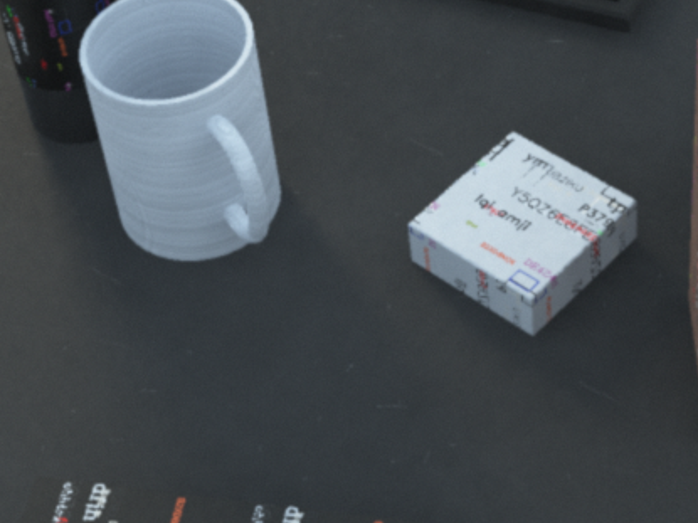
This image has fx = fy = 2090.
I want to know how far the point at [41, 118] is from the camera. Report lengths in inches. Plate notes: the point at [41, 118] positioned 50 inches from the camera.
50 inches
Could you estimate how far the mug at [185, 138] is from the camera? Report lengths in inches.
Roughly 44.5 inches
